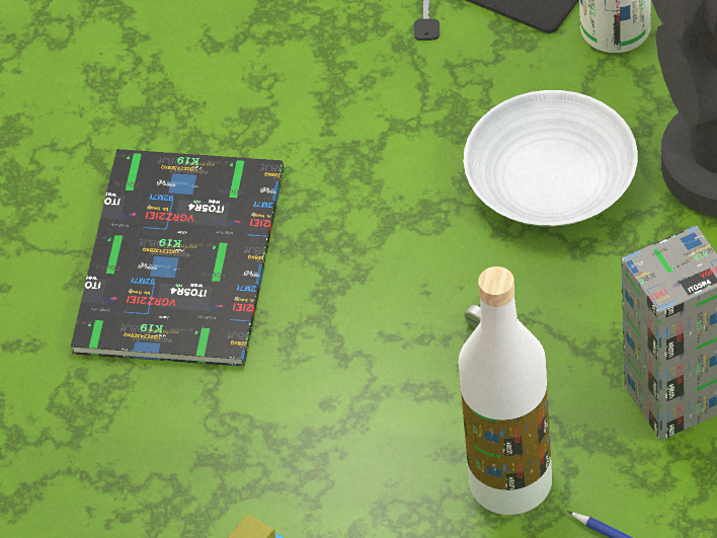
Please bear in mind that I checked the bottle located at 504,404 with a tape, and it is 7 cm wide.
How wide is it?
7 cm
